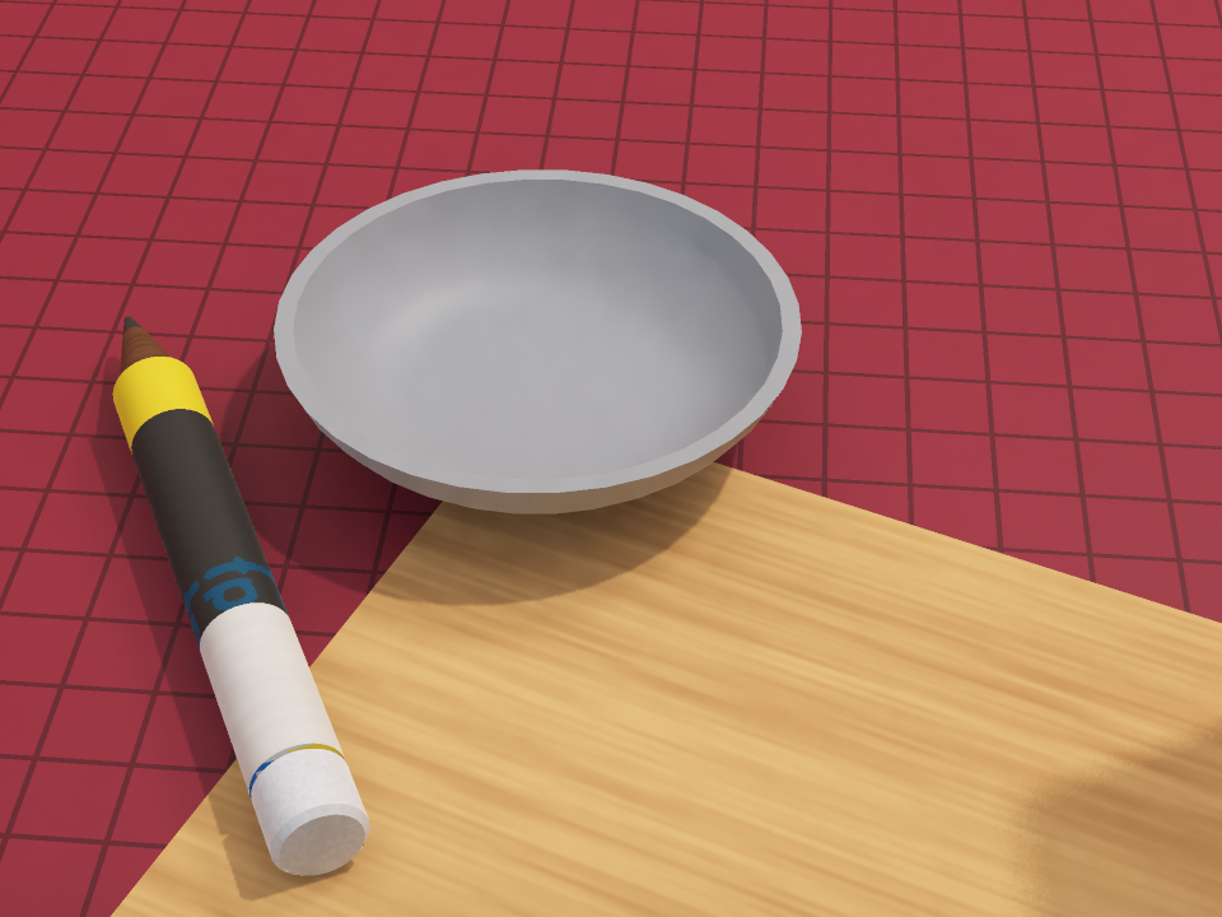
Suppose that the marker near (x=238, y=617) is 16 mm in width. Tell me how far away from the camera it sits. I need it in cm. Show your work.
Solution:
Physical span = 1.6 cm, as given
Endpoints: (186, 608), (273, 578)
Span in the image = √((273 − 186)² + (608 − 578)²) = 92 px
Focal length ≈ 2180 px
Distance from the camera = focal length × physical span / span in the image = 2180 × 1.6 / 92 = 37.9 cm
